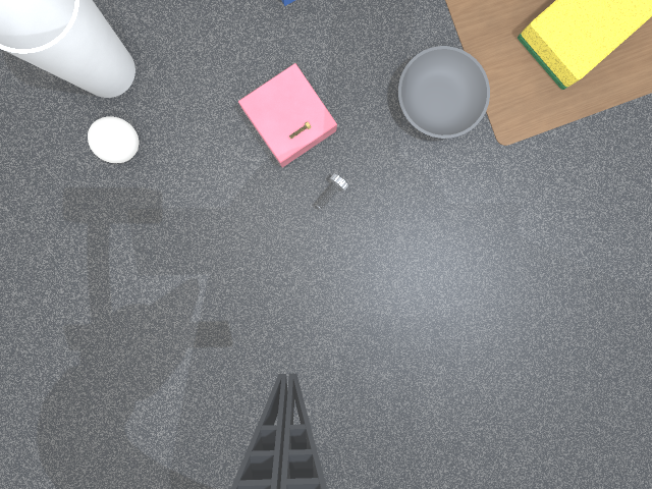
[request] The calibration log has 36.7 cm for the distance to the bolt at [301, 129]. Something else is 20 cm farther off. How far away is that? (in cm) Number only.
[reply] 56.7
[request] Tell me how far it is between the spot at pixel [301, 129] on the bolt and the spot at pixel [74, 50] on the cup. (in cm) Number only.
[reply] 18.6
